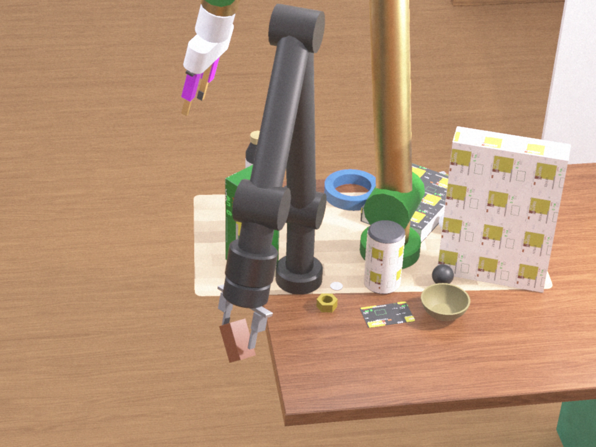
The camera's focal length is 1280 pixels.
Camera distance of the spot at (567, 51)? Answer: 3.51 metres
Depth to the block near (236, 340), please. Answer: 1.97 metres
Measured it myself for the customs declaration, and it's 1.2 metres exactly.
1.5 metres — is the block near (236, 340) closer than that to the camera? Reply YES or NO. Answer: YES
